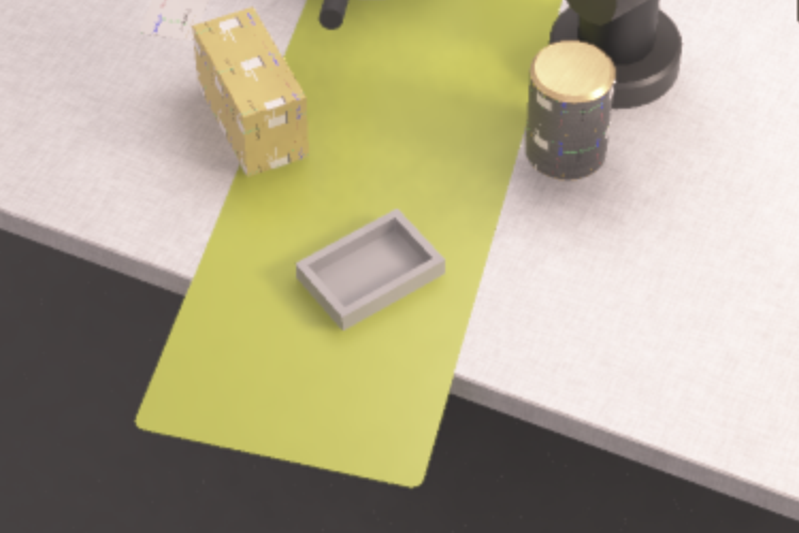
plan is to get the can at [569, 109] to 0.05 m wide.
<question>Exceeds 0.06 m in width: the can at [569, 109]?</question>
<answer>yep</answer>
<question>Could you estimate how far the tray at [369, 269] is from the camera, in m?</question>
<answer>The tray at [369, 269] sits about 1.84 m away.</answer>
